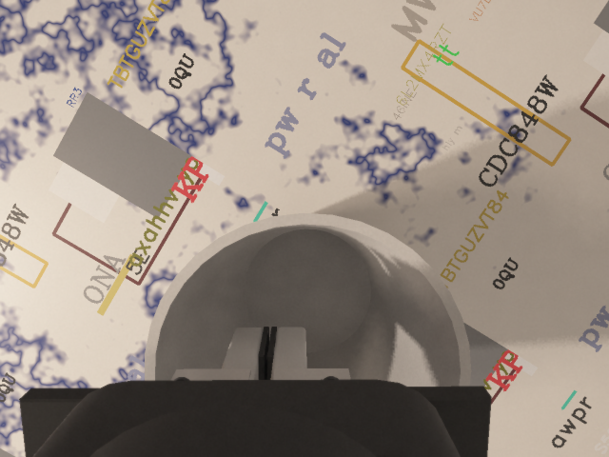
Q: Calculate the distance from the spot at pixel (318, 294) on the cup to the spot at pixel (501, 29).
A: around 14.1 centimeters
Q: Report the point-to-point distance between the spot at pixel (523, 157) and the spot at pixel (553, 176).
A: around 1.6 centimeters
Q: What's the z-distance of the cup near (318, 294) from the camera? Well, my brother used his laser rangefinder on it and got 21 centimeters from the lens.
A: 21 centimeters
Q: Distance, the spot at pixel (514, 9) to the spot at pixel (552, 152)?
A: around 6 centimeters
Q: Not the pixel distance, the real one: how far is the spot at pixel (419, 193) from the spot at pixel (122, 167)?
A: around 12.7 centimeters
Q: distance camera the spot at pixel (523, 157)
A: around 20.5 centimeters
